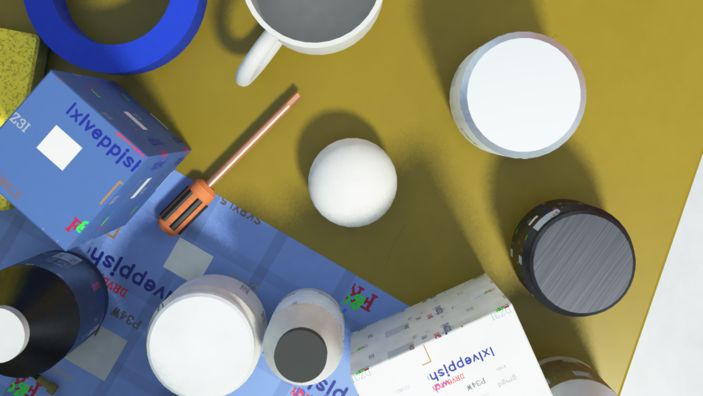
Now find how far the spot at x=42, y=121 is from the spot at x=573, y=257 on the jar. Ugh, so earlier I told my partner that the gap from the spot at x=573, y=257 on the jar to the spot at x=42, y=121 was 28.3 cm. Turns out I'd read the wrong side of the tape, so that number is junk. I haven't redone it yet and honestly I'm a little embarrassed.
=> approximately 32.3 cm
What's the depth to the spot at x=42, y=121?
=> approximately 80.4 cm
